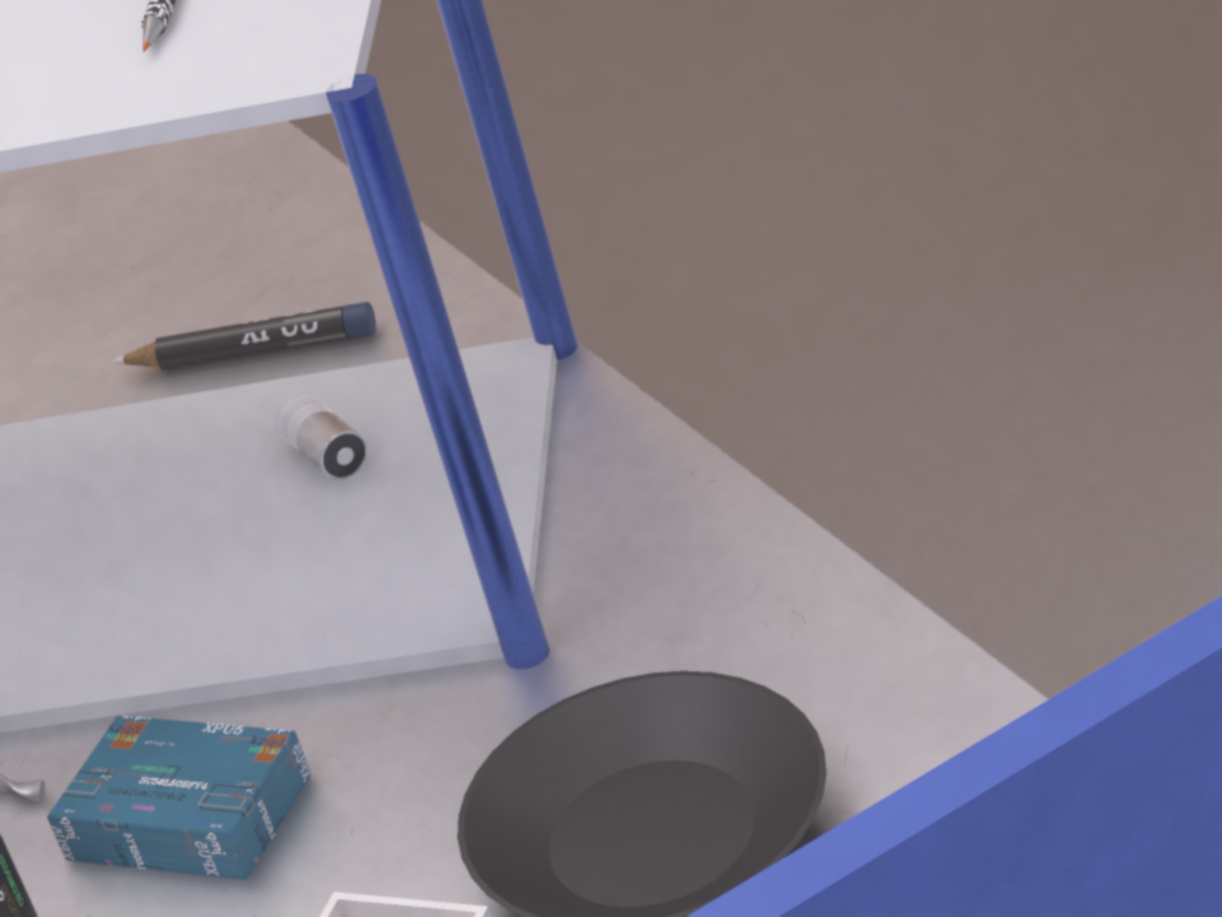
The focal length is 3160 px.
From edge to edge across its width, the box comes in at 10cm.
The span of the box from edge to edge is 10cm.
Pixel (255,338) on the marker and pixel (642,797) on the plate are 47cm apart.
